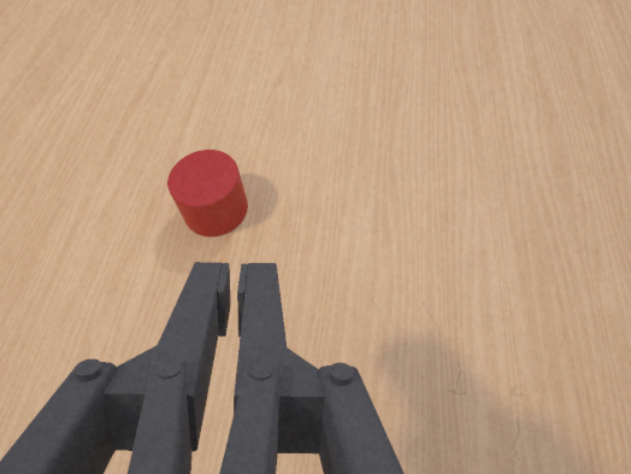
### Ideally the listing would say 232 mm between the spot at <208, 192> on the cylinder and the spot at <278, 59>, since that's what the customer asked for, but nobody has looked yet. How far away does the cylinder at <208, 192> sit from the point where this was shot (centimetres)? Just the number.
23.4

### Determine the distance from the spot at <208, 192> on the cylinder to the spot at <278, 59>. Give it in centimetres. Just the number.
16.1

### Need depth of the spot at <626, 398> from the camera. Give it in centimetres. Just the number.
21

